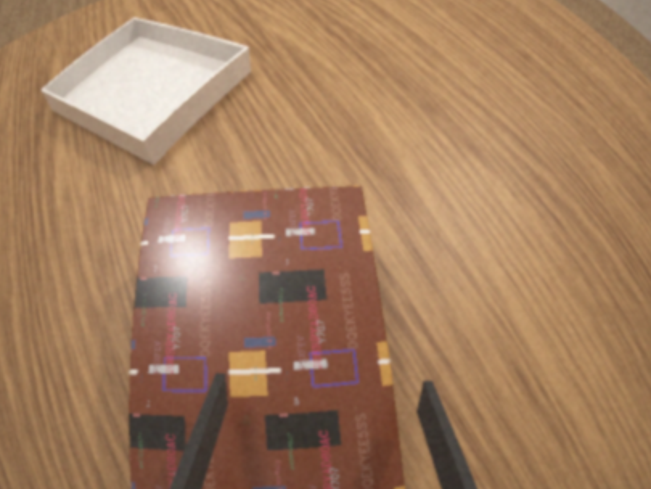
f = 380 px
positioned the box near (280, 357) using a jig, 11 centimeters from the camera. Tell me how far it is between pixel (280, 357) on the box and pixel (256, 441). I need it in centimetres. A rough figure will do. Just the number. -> 3
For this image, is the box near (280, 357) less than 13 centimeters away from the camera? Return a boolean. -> True
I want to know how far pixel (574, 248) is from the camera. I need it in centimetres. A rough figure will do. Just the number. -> 18
